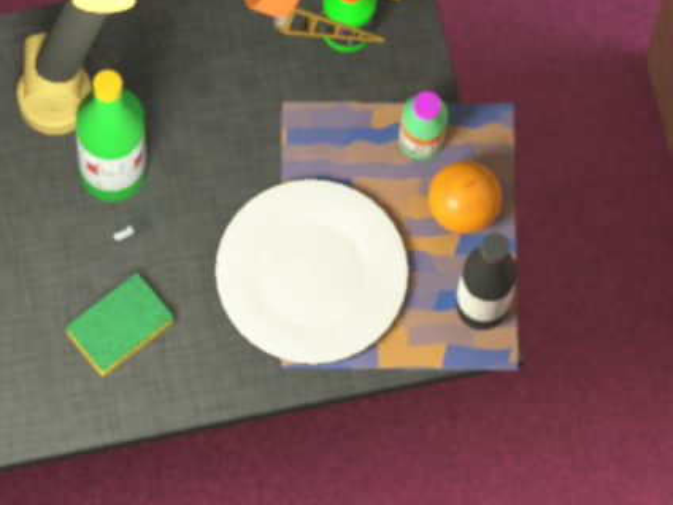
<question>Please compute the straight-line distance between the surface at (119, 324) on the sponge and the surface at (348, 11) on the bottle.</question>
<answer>44 cm</answer>
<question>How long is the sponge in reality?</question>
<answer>11 cm</answer>
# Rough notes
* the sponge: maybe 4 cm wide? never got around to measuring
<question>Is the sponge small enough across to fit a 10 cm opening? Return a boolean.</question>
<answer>true</answer>
